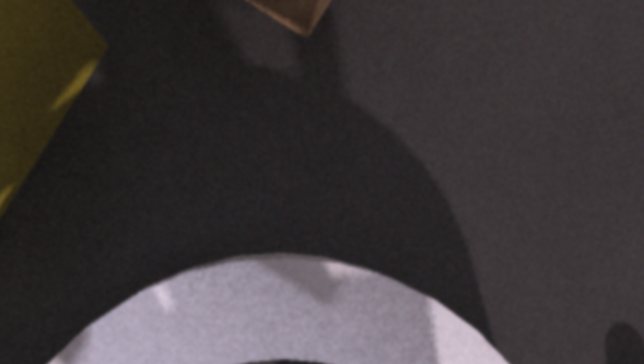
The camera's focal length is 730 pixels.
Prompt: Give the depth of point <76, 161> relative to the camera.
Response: ~15.7 centimeters

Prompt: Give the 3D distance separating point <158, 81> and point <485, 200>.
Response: ~7.7 centimeters

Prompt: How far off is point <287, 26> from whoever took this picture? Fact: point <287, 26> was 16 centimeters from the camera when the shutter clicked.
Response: 16 centimeters

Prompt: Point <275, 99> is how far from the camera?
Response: ~16.1 centimeters

